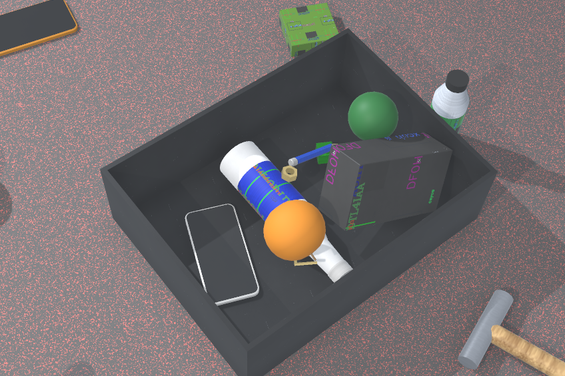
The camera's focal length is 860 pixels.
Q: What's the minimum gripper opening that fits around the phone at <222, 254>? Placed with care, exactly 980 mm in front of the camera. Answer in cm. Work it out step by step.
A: Distance ≈ 98.0 cm, as given
Edge pixels: (196, 261), (246, 247)
Span in pixels = sqrt((246 - 196)^2 + (261 - 247)^2) = 52 px
Actual span = distance * span in pixels / focal length = 98.0 * 52 / 860 = 5.9 cm
